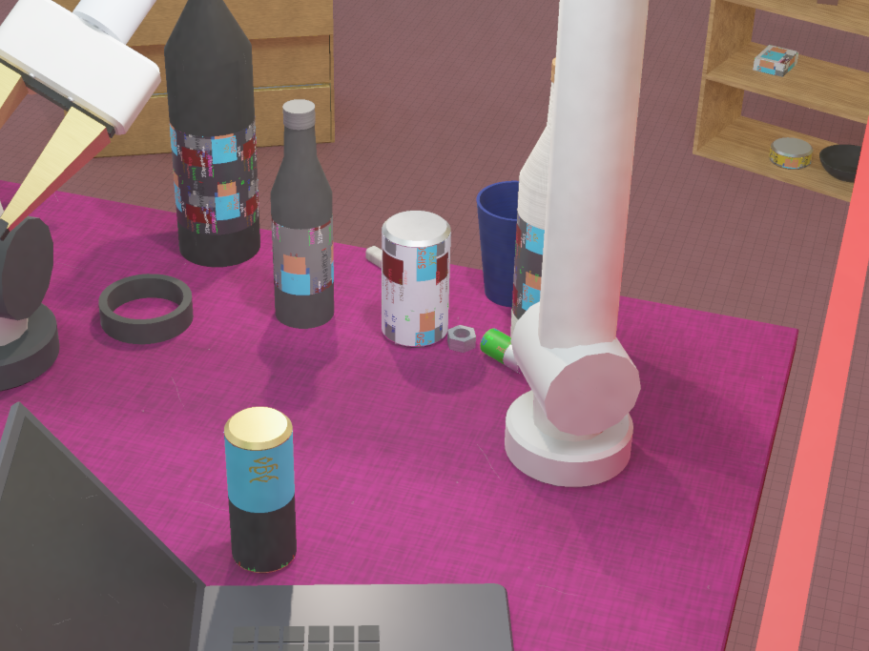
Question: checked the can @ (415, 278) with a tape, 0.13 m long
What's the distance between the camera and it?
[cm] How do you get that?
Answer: Actual size = 13.0 cm (as stated)
Edge pixels: (416, 211), (416, 347)
Size in pixels = 347 - 211 = 136 px
Focal length ~ 1570 px
Depth = focal length * actual size / size in pixels = 1570 * 13.0 / 136 = 150.1 cm
